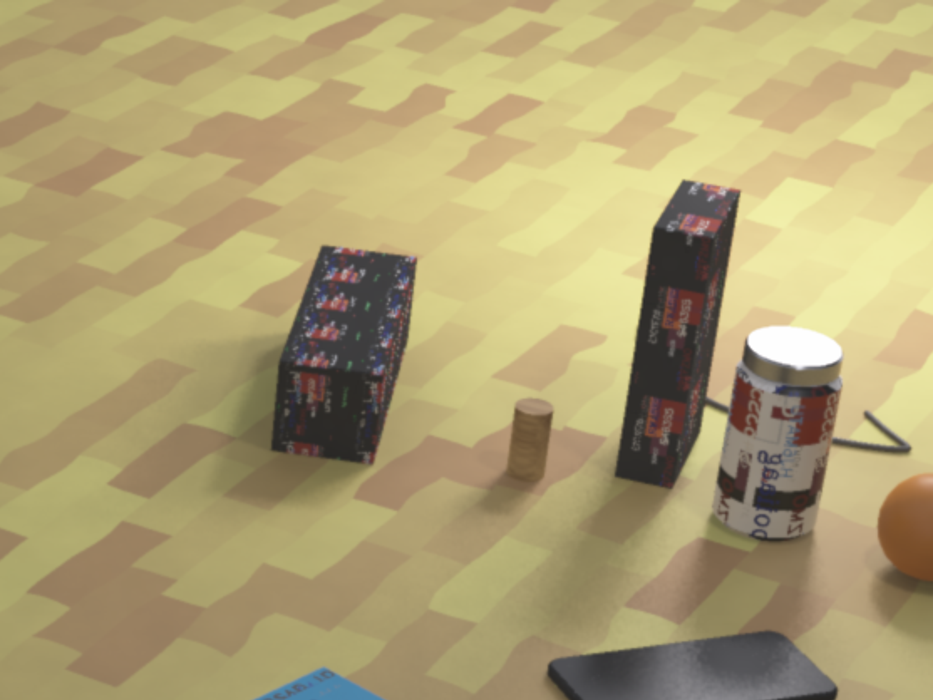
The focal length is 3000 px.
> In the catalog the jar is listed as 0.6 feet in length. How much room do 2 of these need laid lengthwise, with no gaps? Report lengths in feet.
1.2 feet
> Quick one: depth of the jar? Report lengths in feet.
8.3 feet
